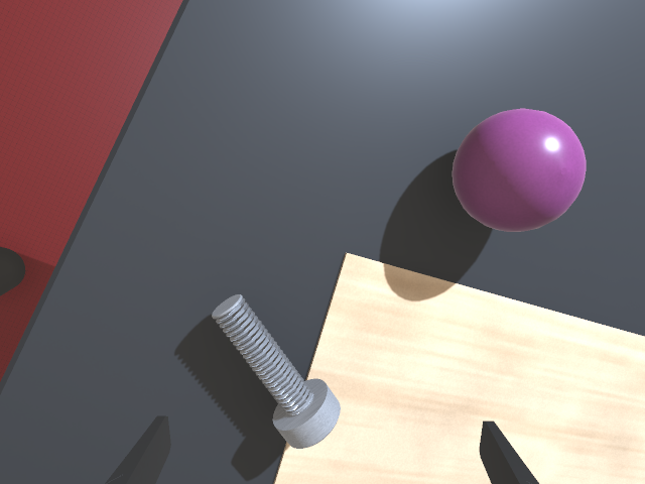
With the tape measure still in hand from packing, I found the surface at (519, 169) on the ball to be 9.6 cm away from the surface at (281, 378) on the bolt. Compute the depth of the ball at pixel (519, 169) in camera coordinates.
The depth is 12.4 cm.
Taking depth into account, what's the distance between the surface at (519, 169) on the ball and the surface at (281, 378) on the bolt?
It comes to 9.6 cm.
